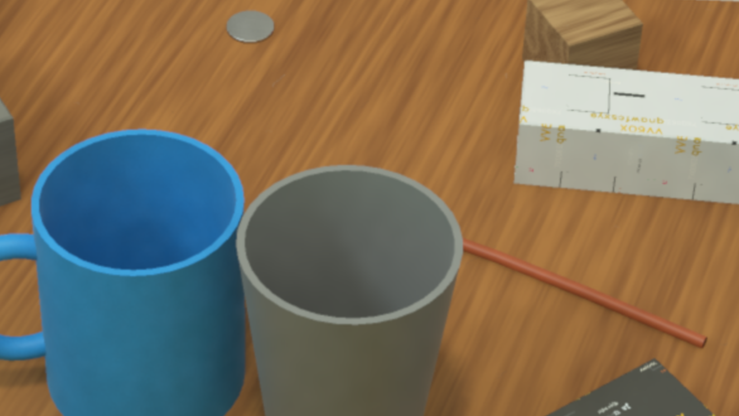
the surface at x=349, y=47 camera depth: 1131 millimetres
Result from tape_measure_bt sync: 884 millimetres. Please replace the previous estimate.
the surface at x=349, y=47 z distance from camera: 884 millimetres
